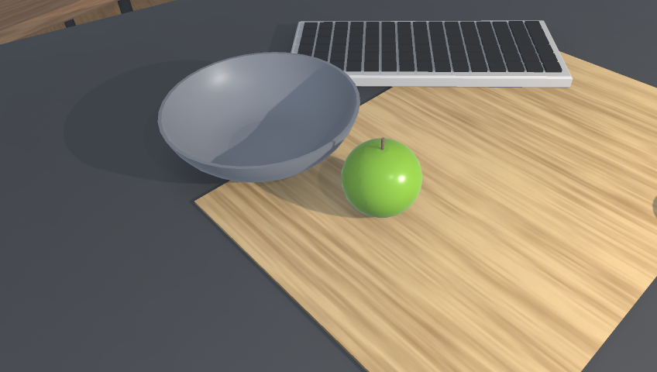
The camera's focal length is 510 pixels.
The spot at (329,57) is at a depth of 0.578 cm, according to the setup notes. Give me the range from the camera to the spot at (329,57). That 0.578 cm doesn't fit this picture. I'd estimate 0.578 m.
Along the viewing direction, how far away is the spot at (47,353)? About 0.344 m
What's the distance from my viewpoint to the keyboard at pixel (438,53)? About 0.57 m
